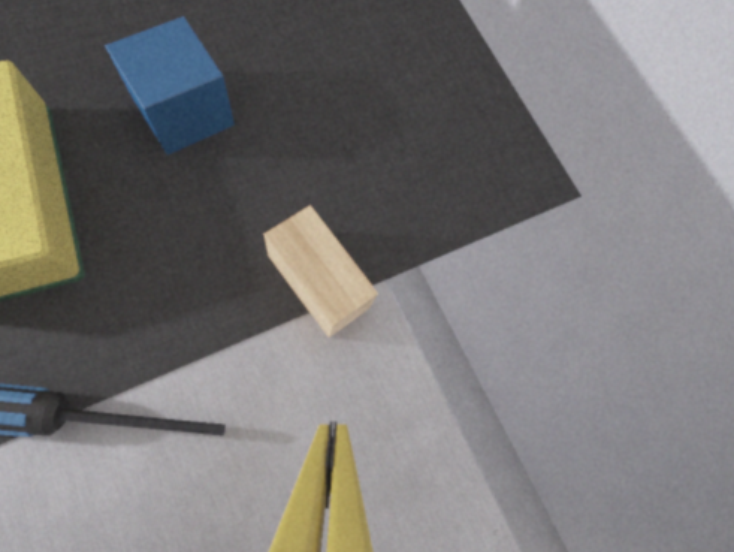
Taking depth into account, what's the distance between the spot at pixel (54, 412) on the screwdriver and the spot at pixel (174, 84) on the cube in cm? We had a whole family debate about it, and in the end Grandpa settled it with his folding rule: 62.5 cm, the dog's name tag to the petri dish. 16.8
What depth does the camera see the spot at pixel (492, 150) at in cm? 30.7
